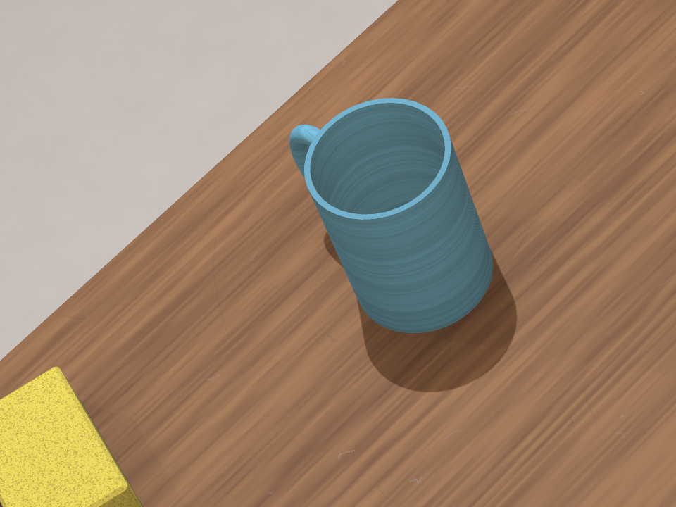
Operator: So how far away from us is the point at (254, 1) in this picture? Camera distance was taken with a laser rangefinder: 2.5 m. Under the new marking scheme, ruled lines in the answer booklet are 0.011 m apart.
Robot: The answer is 2.5 m.
